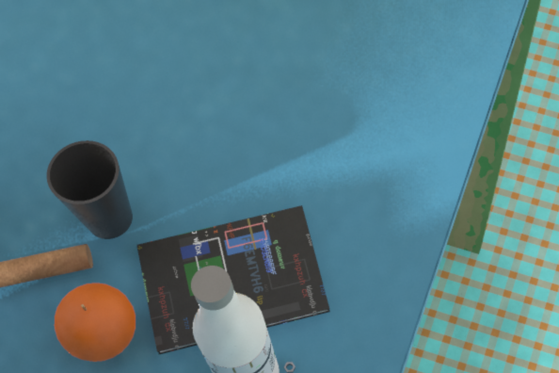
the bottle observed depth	79 cm
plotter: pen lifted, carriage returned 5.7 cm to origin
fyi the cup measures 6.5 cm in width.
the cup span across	6.5 cm
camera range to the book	97 cm
